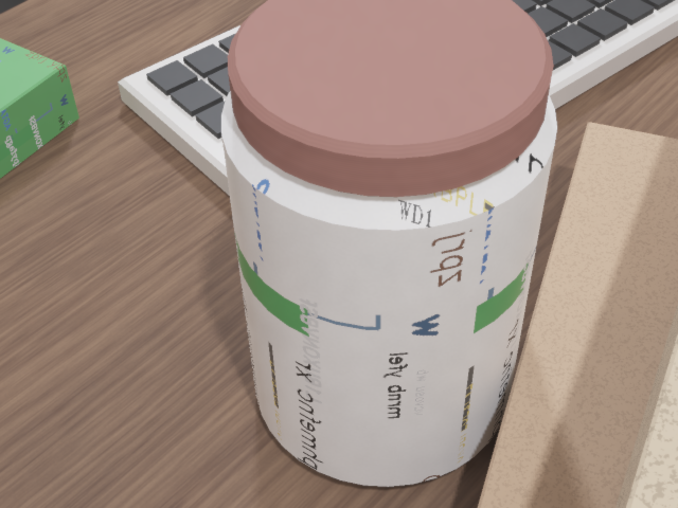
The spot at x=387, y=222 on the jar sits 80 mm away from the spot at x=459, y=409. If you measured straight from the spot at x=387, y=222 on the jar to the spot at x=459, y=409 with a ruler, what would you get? You said it's 80 mm.
